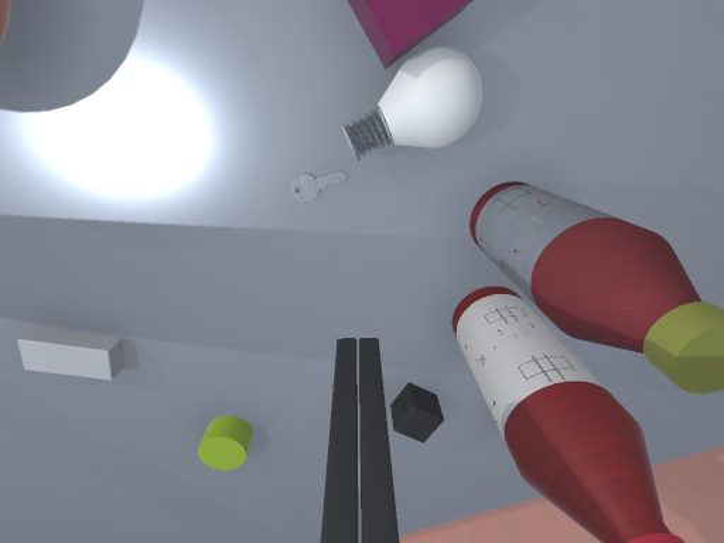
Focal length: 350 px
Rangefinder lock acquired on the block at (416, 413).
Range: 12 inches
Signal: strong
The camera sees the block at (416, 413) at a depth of 12 inches.
